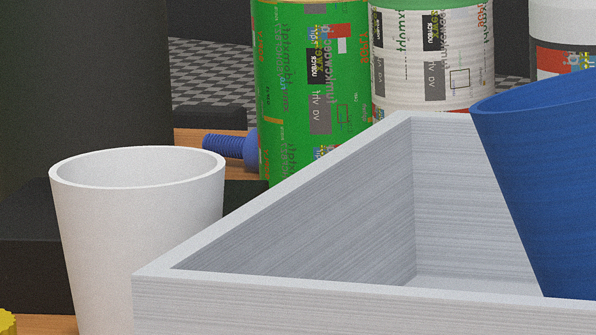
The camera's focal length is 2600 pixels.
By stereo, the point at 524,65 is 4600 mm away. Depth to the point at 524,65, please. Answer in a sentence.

You said it's 4600 mm.

